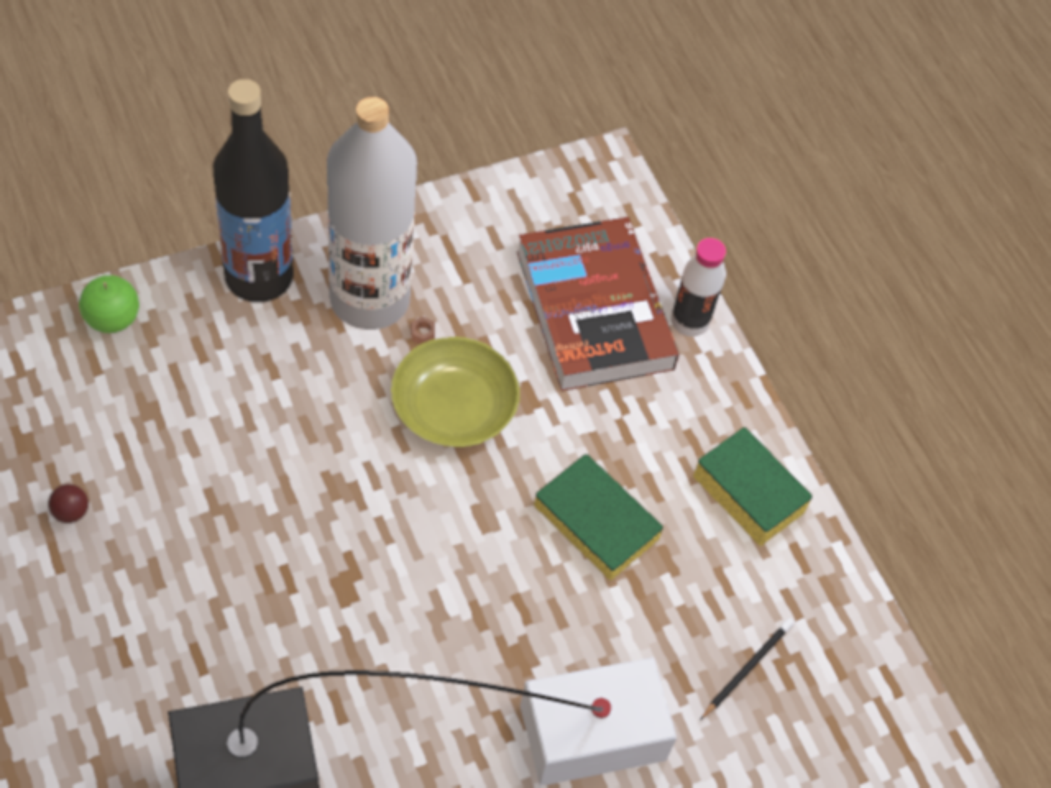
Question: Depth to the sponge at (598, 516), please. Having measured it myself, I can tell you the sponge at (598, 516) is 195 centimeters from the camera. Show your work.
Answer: Depth = 195.0 cm (from the question)
Answer: 195.0 cm
